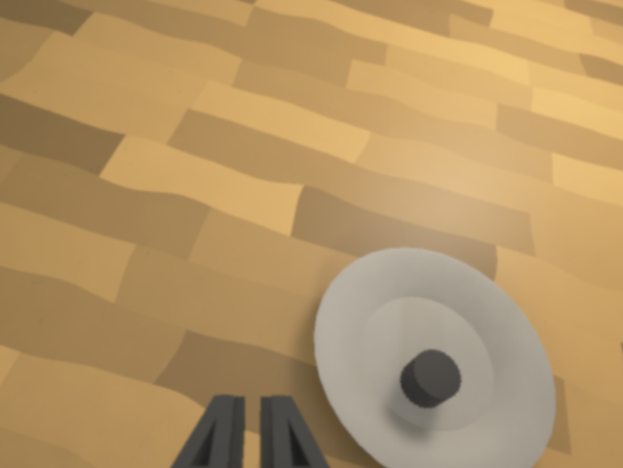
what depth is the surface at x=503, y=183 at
Roughly 48.3 cm.

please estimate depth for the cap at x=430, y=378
Roughly 32.8 cm.

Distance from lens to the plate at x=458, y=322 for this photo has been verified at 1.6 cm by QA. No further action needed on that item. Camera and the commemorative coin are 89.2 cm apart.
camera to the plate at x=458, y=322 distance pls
About 38.4 cm, going by the photo. Is 1.6 cm a typo?

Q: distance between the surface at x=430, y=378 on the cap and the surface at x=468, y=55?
Roughly 41.5 cm.

